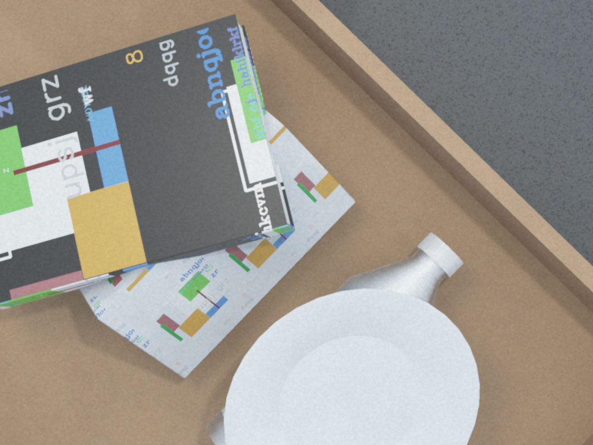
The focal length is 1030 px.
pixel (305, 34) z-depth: 721 mm
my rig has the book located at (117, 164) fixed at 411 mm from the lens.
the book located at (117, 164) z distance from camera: 411 mm
